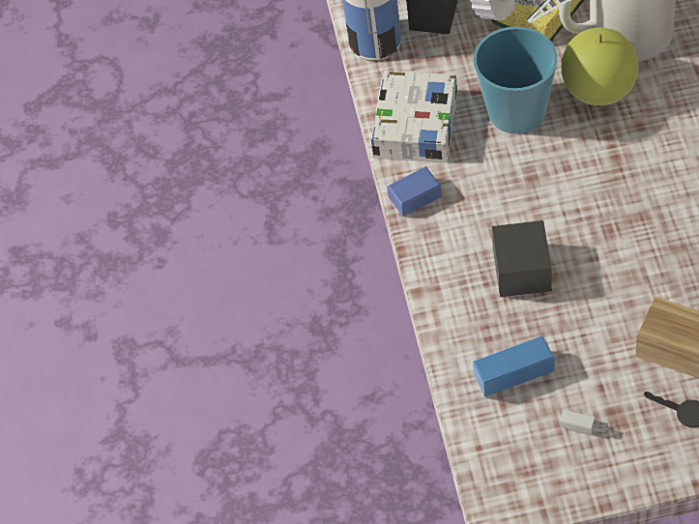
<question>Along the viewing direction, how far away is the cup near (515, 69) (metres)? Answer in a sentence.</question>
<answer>The camera is 1.77 m from the cup near (515, 69).</answer>
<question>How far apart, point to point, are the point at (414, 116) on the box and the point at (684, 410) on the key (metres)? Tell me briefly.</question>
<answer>0.4 m</answer>
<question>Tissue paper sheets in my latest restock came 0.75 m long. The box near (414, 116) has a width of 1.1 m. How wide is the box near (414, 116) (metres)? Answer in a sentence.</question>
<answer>1.1 m can't be right. It looks like about 0.07 m.</answer>
